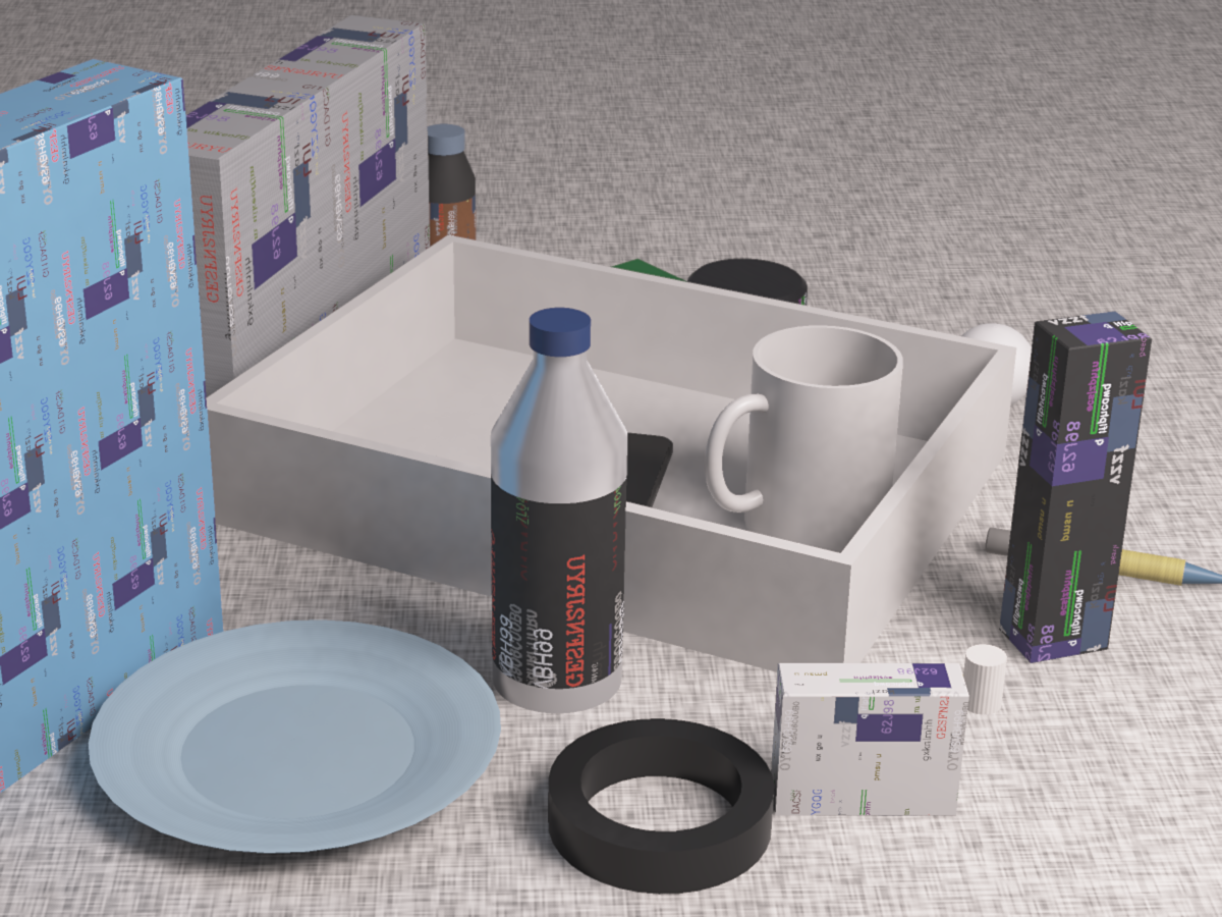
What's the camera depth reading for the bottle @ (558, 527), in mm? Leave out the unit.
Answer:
1089
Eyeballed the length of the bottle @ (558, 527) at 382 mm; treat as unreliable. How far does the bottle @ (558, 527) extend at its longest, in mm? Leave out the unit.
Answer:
211
